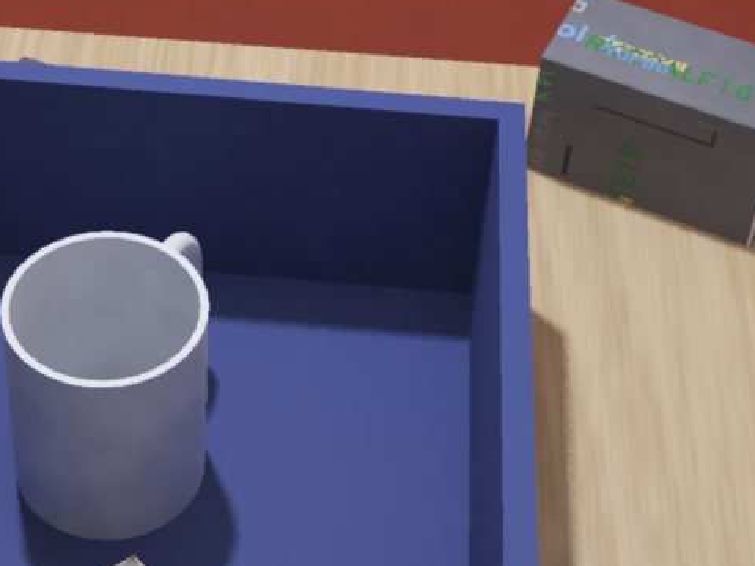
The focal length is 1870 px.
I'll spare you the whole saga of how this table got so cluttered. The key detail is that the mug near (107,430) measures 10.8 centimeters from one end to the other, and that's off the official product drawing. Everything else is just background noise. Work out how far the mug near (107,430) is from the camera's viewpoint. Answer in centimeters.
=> 62.6 centimeters.
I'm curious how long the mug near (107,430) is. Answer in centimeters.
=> 10.8 centimeters.
